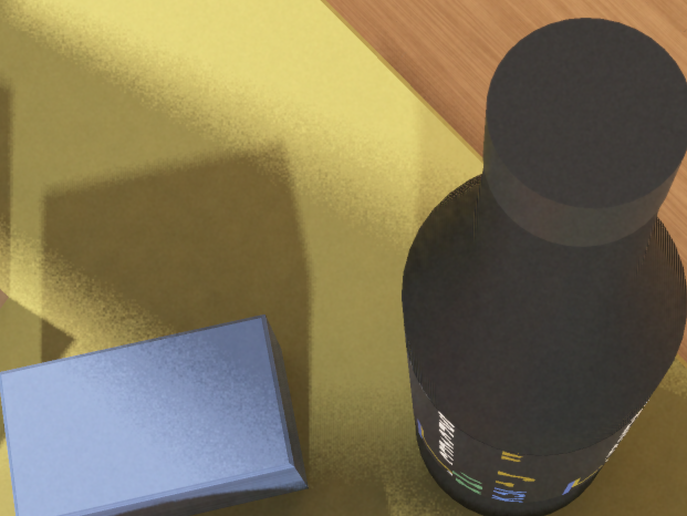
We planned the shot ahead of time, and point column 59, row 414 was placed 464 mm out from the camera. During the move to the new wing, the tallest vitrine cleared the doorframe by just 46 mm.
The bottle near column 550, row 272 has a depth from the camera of 268 mm.
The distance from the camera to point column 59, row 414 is 464 mm.
